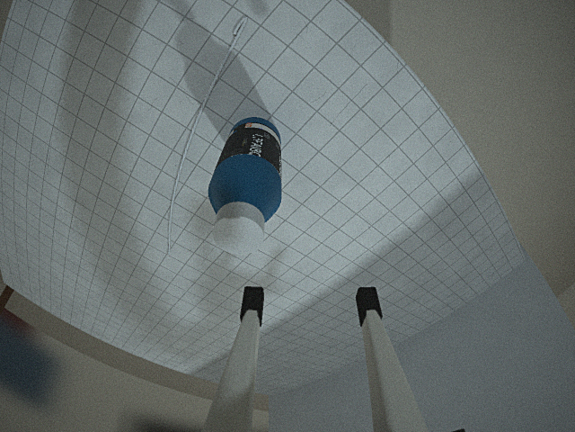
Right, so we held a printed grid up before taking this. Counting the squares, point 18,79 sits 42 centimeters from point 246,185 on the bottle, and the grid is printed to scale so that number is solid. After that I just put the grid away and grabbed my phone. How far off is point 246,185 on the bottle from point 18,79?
42 centimeters.

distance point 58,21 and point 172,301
Approximately 57.2 centimeters.

